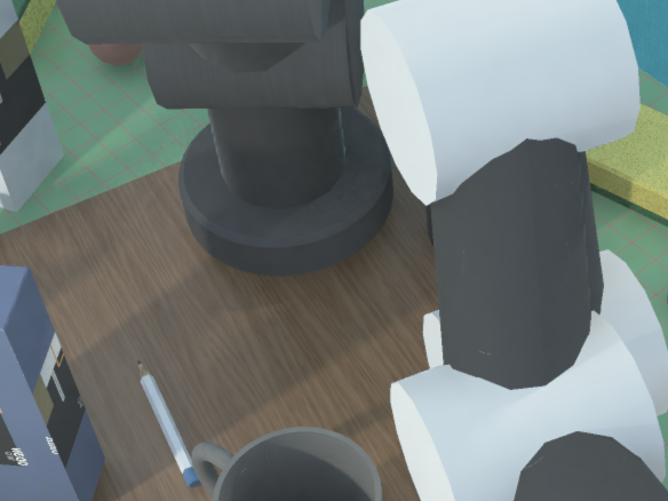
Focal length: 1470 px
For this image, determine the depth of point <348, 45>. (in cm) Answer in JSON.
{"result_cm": 81.2}
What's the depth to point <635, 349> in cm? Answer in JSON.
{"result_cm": 63.4}
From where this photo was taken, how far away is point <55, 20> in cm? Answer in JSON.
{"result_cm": 111.6}
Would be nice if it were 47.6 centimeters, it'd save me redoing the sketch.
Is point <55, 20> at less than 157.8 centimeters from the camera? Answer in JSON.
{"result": true}
